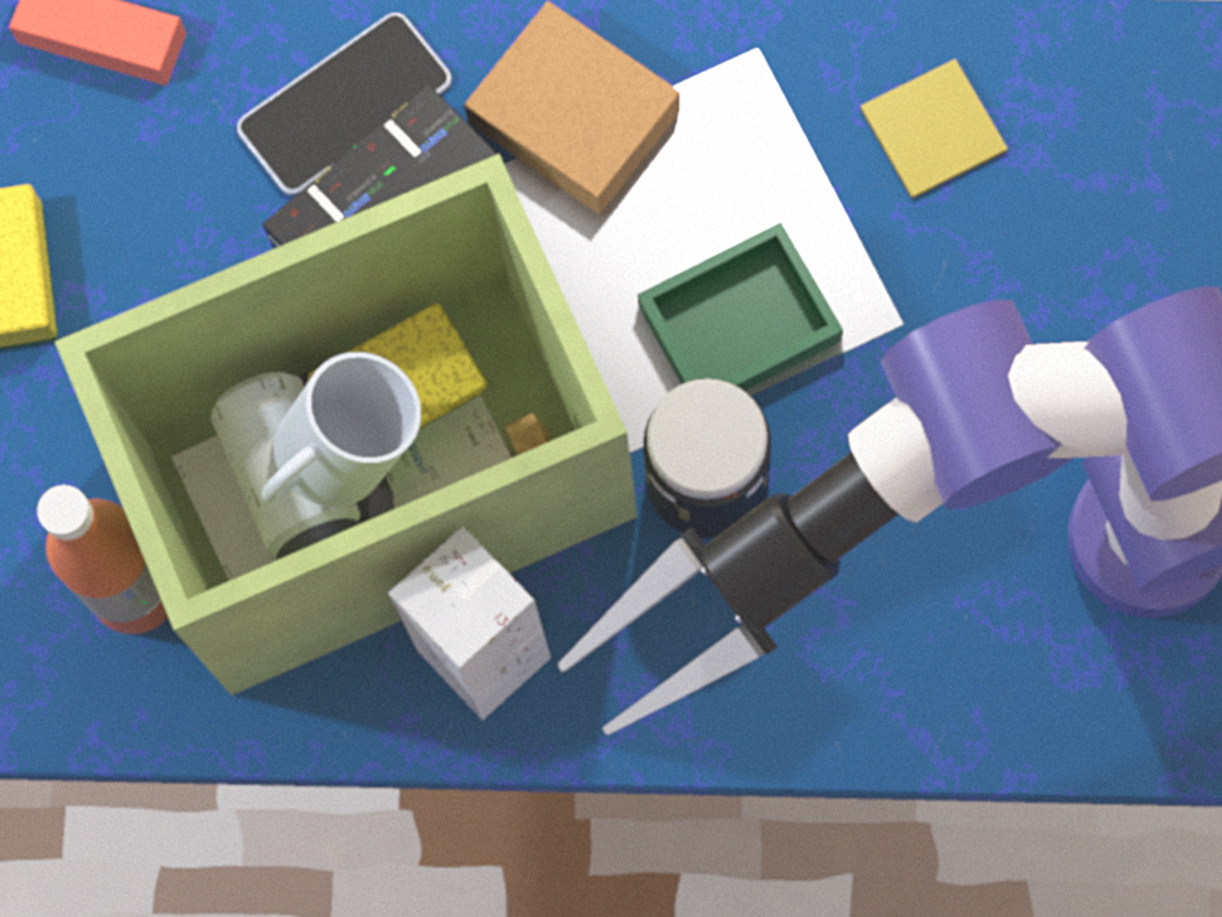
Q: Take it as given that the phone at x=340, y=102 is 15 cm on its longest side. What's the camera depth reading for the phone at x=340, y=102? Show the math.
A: Actual size = 15.0 cm (your figure)
Edge pixels: (260, 162), (427, 45)
Apparent size = √((427 - 260)² + (162 - 45)²) = 204 px
Focal length ≈ 3020 px
Depth = focal length × actual size / apparent size = 3020 × 15.0 / 204 = 222.1 cm
